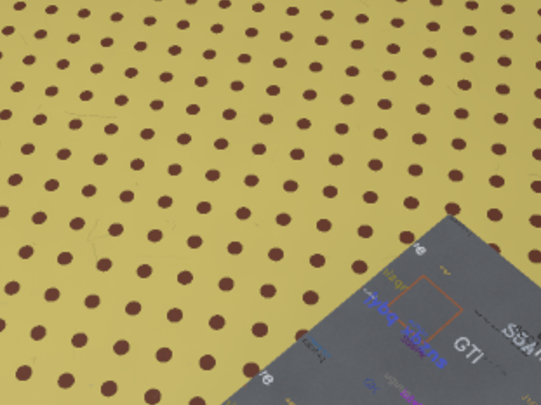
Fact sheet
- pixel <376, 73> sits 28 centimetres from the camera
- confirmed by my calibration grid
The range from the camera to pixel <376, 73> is 28 centimetres.
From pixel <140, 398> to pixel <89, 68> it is 12 centimetres.
